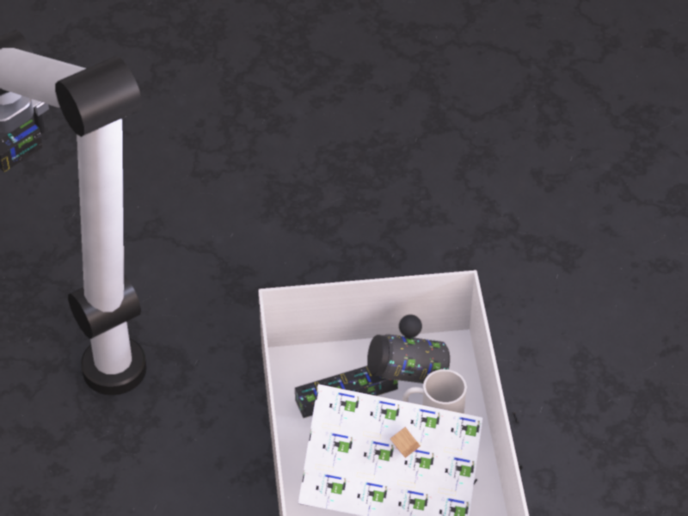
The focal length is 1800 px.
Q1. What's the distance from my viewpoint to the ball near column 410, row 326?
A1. ~325 cm

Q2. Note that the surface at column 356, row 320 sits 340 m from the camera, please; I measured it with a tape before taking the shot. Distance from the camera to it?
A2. 340 m can't be right. It looks like about 336 cm.

